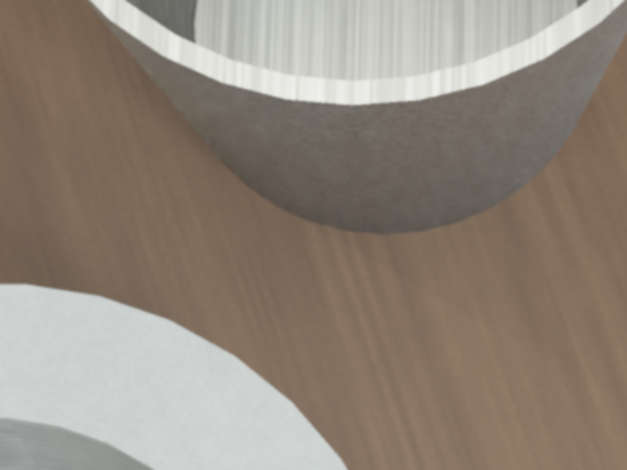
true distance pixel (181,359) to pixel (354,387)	53 mm.
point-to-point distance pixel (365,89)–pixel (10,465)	87 mm.
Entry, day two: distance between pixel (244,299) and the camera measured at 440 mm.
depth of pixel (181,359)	388 mm.
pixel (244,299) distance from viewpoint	440 mm.
